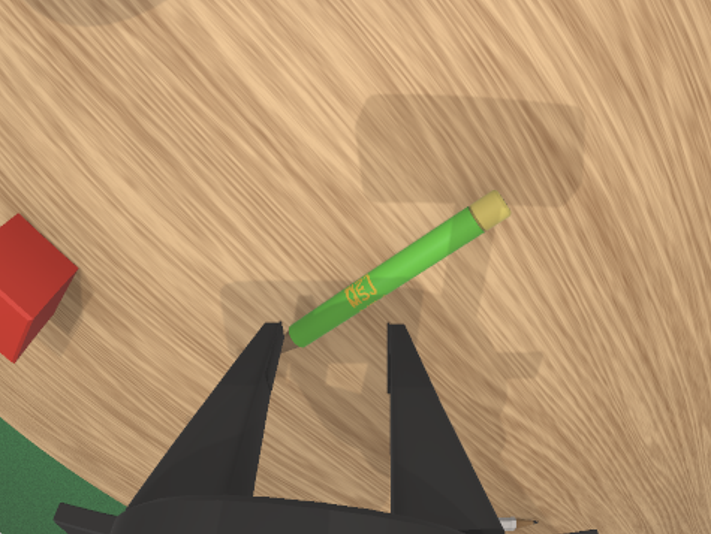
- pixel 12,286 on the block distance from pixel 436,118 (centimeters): 17
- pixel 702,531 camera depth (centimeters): 31
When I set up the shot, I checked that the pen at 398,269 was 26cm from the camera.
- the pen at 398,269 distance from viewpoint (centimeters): 26
